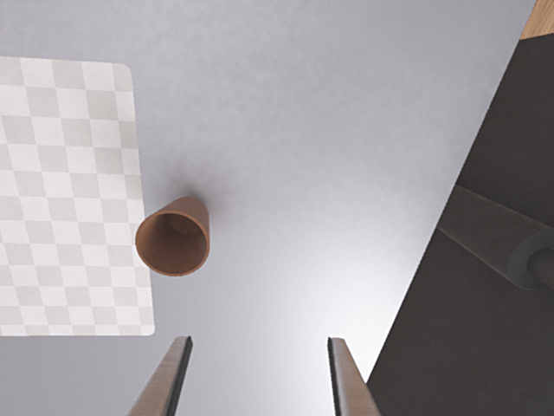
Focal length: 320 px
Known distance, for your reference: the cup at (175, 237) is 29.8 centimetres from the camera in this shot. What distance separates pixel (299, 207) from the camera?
Approx. 31 centimetres
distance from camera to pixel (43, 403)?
Approx. 37 centimetres
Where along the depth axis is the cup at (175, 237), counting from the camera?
29.8 centimetres
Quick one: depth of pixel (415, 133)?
Approx. 29.3 centimetres
